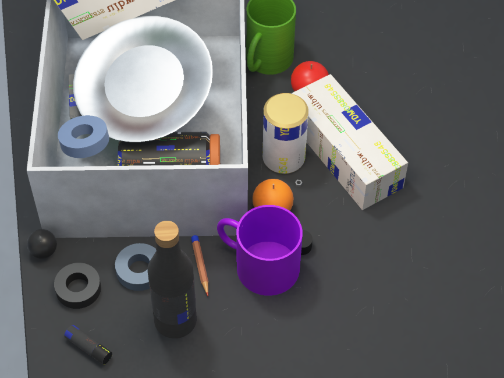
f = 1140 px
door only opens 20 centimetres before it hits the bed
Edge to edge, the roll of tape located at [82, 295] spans 6 centimetres.
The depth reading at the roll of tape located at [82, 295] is 160 centimetres.
